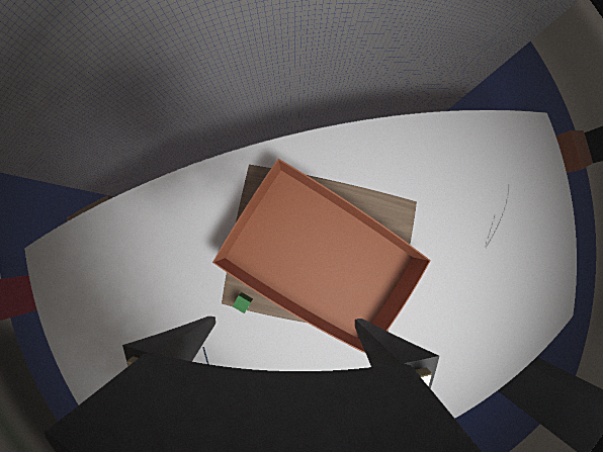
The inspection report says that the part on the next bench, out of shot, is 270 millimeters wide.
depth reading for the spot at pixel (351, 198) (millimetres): 411
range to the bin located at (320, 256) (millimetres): 403
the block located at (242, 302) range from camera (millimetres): 376
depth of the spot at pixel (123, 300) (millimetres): 391
